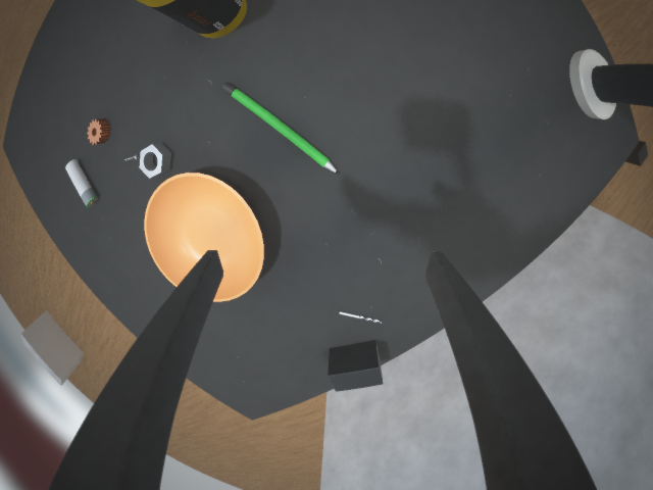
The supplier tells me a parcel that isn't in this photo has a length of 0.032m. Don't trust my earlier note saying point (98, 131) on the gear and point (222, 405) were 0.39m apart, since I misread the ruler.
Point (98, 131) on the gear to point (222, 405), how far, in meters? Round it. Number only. 2.02
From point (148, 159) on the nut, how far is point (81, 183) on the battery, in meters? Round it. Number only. 0.13
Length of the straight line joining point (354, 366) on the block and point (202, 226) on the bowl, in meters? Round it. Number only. 0.24
